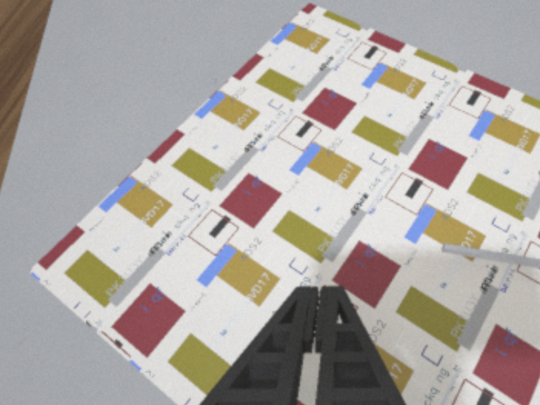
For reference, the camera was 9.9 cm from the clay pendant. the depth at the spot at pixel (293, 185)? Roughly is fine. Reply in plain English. Close to 15 cm.
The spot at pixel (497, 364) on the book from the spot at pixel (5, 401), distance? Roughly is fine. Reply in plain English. Somewhere around 17 cm.
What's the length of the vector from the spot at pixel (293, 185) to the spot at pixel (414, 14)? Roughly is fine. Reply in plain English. Estimated: 14 cm.
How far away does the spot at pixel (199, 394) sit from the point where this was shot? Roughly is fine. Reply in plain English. It's 13 cm away.
